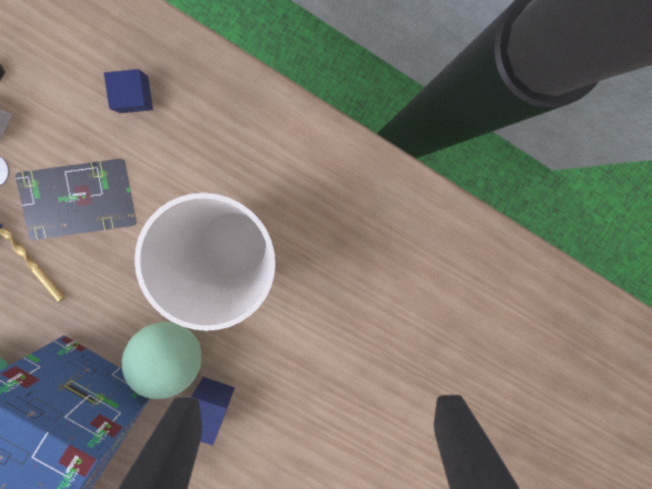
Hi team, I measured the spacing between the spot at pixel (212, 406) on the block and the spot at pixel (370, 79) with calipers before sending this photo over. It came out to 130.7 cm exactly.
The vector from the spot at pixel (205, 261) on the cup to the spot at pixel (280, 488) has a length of 27.2 cm.
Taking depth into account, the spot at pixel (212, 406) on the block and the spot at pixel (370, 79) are 130.7 cm apart.
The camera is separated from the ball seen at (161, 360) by 38.1 cm.
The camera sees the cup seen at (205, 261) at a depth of 43.4 cm.
